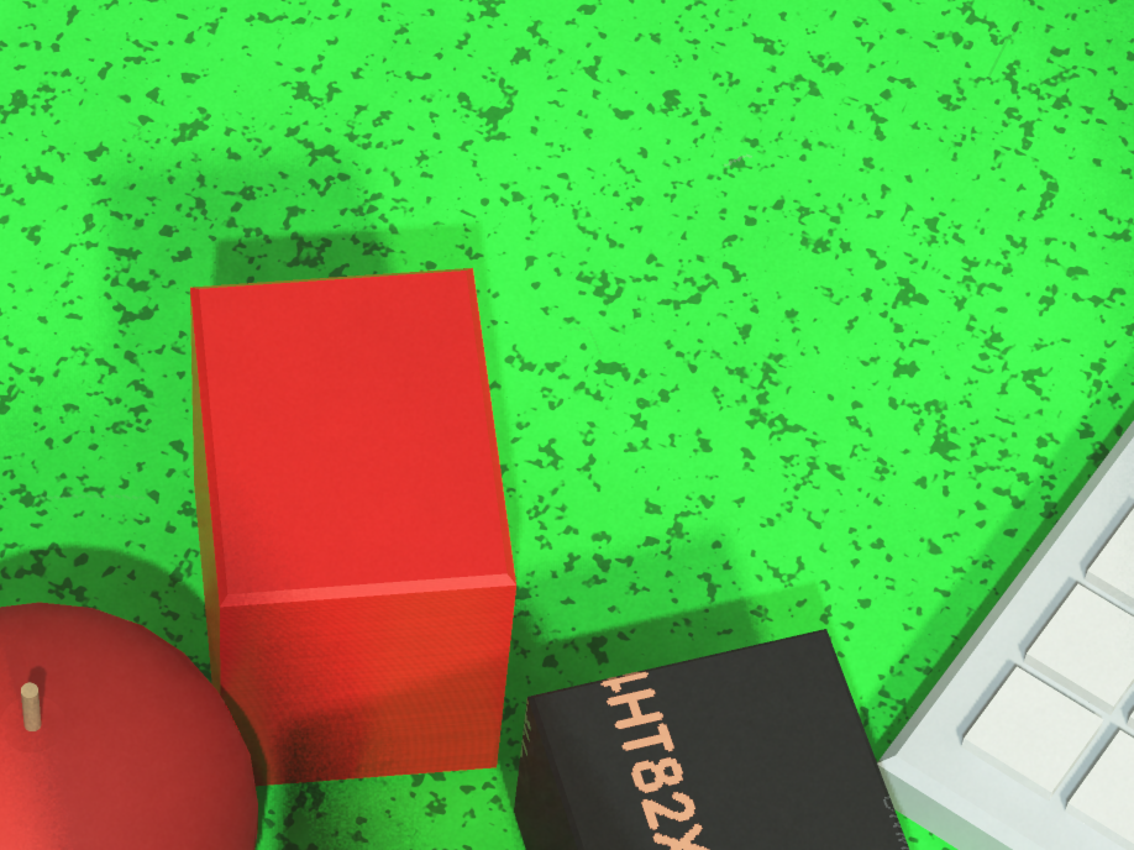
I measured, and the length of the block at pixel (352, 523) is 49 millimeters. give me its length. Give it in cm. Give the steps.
Physical span ≈ 4.9 cm, as given
No estimate is needed, so the answer is 4.9 cm.
